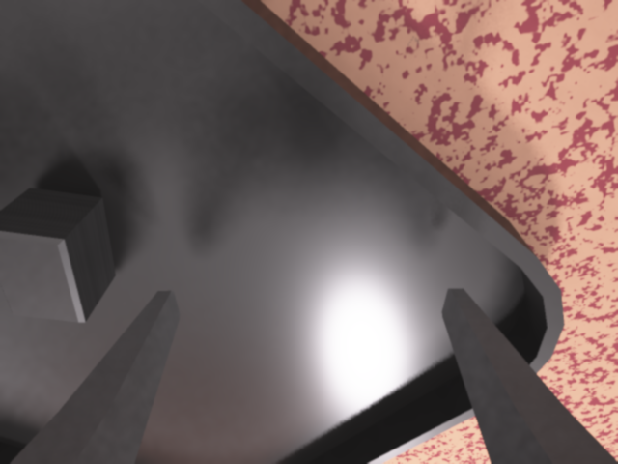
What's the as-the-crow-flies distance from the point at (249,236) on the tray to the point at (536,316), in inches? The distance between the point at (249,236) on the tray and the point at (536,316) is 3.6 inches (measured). 3.6 inches
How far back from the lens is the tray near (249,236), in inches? 4.4 inches
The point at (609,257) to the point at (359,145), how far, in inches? 3.5 inches
